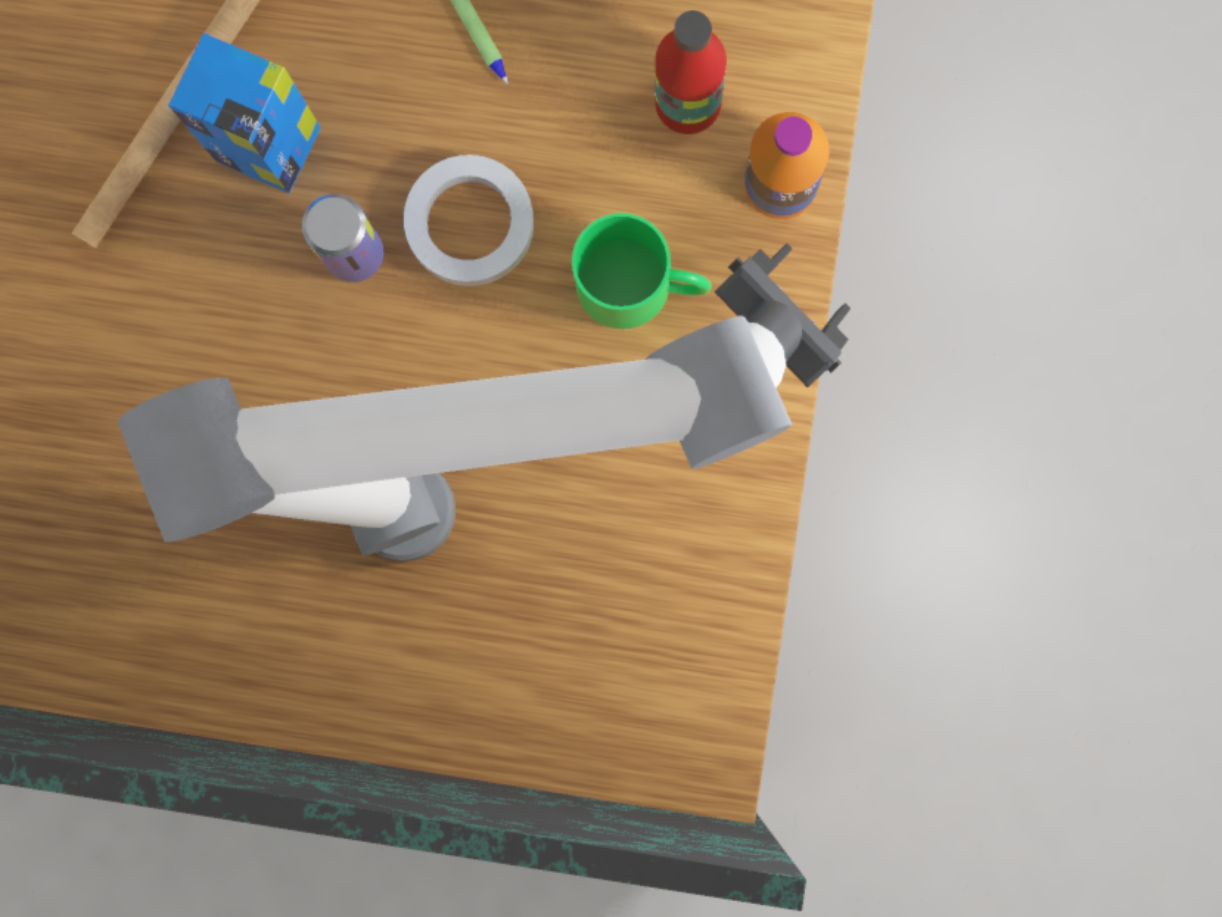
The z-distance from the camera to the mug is 198cm.
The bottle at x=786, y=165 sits 184cm from the camera.
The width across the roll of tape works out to 11cm.
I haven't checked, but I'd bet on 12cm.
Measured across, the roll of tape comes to 11cm.
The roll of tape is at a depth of 197cm.
